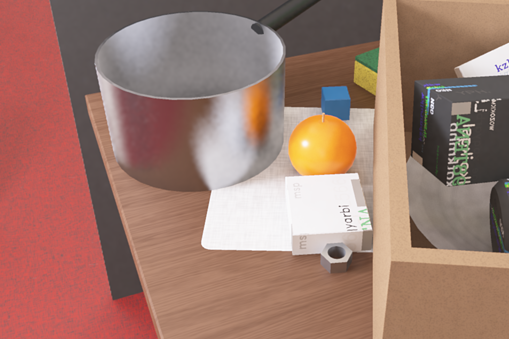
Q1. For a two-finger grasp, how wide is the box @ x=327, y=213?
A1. 3 inches.

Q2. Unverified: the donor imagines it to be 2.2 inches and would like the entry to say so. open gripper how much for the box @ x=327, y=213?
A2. 3 inches.

